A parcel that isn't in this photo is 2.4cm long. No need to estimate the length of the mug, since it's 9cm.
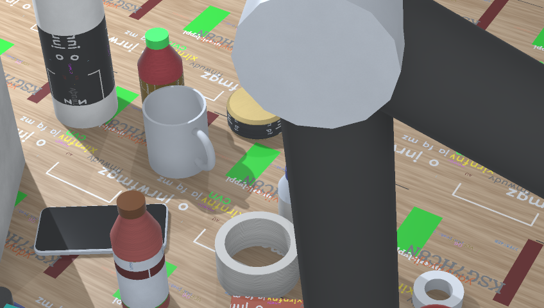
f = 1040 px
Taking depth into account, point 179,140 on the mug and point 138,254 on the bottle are 17.7cm apart.
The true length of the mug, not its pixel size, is 9cm.
